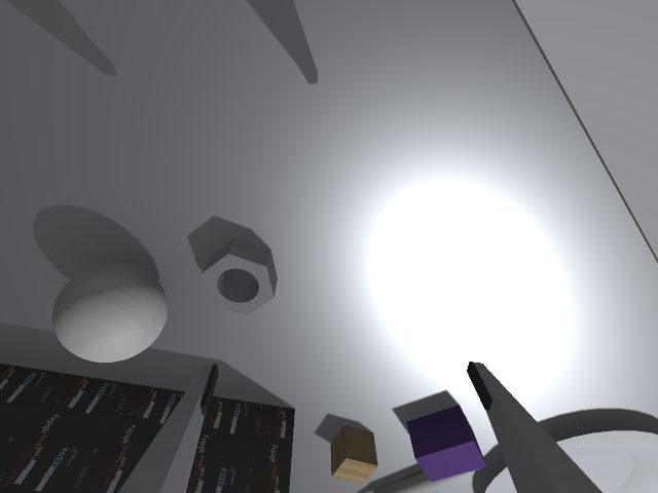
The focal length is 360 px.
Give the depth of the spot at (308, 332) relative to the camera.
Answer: 256 mm
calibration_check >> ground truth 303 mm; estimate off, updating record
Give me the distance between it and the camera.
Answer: 303 mm
